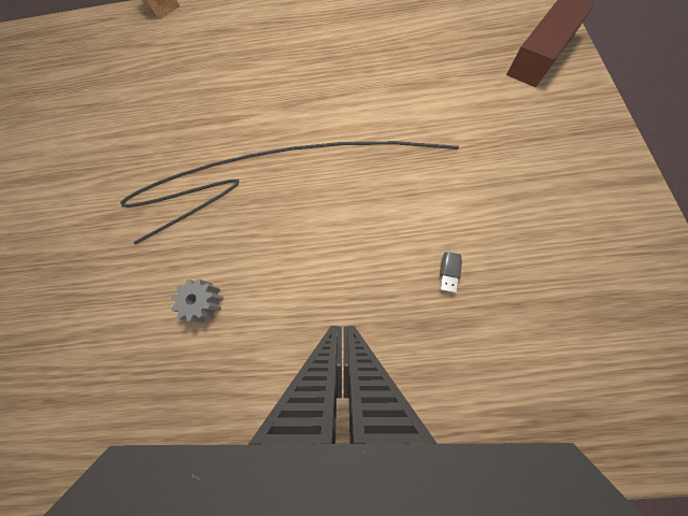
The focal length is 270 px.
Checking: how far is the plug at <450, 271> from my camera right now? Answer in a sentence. Seen from the camera, the plug at <450, 271> lies at a depth of 213 mm.
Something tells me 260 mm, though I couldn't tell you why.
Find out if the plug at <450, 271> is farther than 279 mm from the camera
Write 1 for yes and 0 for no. 0
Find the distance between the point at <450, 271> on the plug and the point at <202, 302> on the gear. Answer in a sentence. Between the point at <450, 271> on the plug and the point at <202, 302> on the gear, the distance is 200 mm.
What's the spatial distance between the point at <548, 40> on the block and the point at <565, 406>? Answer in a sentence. Going straight from the point at <548, 40> on the block to the point at <565, 406> covers 316 mm.
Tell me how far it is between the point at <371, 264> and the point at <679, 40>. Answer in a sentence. As the crow flies, the point at <371, 264> to the point at <679, 40> is 1964 mm.
